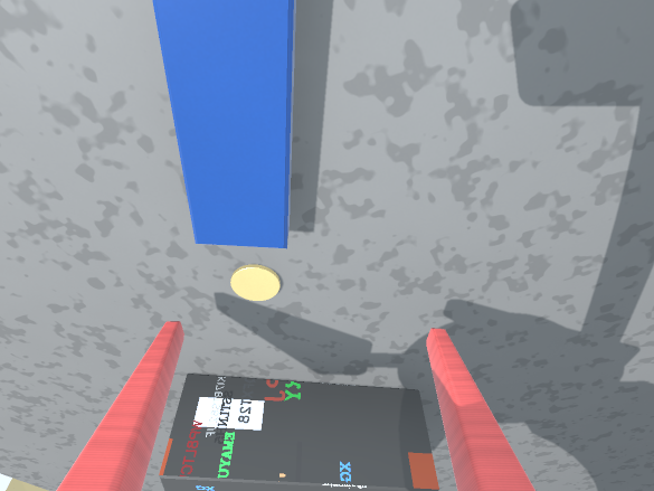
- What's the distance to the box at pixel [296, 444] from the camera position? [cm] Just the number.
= 17.7
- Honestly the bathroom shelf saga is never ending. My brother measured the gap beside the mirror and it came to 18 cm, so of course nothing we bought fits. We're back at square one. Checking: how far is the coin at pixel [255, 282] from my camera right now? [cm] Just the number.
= 14.8
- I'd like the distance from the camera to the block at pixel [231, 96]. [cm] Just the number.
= 8.9
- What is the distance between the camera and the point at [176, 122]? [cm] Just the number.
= 9.3
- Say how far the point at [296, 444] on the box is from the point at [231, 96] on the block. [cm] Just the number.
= 15.2
